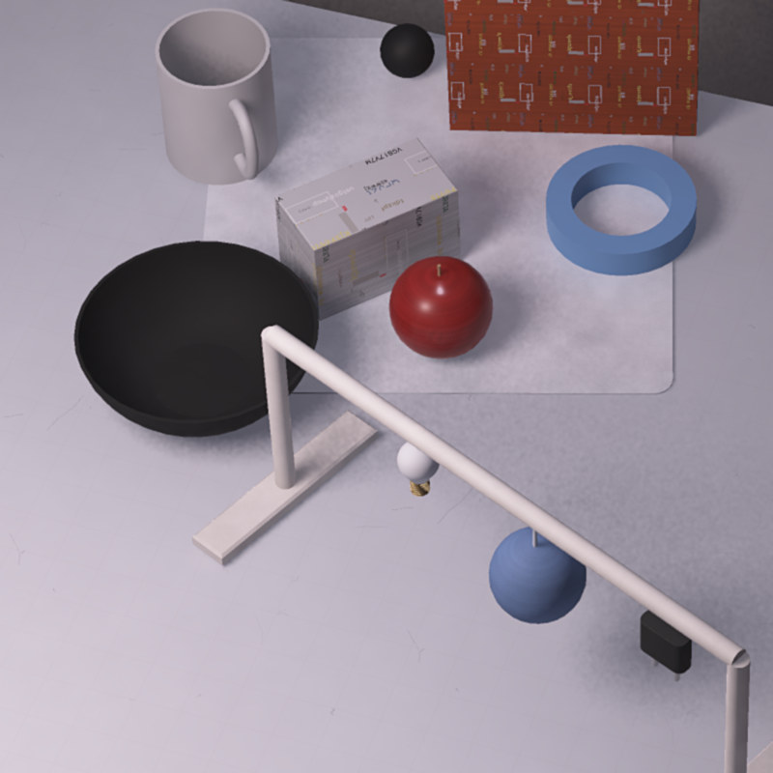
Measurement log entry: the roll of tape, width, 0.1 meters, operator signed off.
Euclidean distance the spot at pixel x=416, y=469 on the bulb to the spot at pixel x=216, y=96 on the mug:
0.4 meters.
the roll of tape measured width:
0.1 meters.
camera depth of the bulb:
2.7 meters.
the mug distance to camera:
3 meters.
